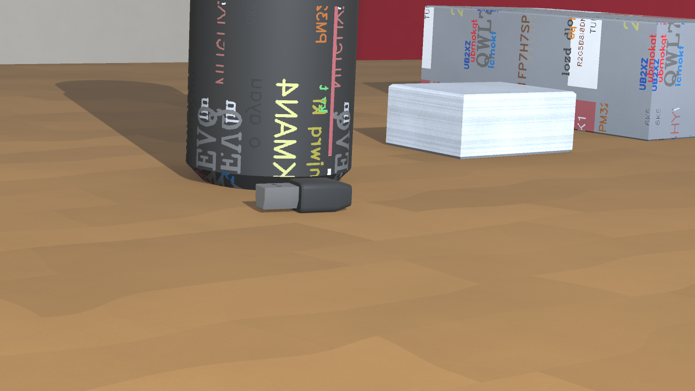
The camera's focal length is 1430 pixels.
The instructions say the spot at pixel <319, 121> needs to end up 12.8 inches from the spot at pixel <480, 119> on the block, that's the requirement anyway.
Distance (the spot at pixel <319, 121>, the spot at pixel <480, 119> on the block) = 5.1 inches
